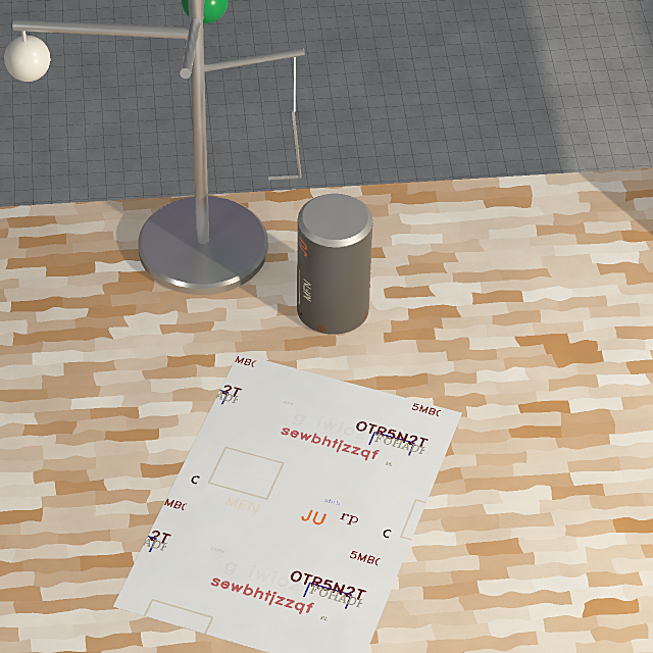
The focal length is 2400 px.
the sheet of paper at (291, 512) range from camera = 2.04 meters
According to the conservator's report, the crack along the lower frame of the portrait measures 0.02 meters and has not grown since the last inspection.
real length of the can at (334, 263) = 0.13 meters
